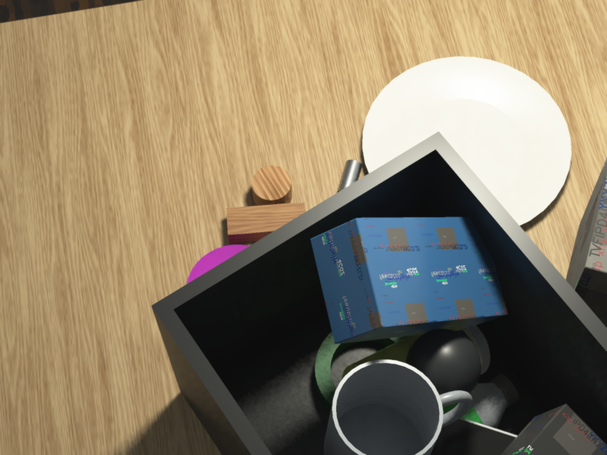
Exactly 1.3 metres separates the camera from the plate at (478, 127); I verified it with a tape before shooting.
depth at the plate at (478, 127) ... 1.3 metres
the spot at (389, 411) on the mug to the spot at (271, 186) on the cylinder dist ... 0.308 metres
